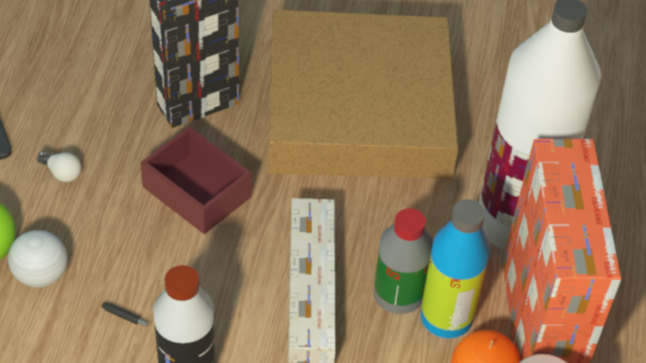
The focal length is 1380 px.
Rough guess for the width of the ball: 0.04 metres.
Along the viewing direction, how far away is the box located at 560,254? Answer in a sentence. Relative to the camera, the box located at 560,254 sits at a depth of 1.22 metres.
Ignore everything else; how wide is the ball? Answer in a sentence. The physical width of the ball comes out to 0.05 metres.
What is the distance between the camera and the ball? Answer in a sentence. The range from the camera to the ball is 1.34 metres.
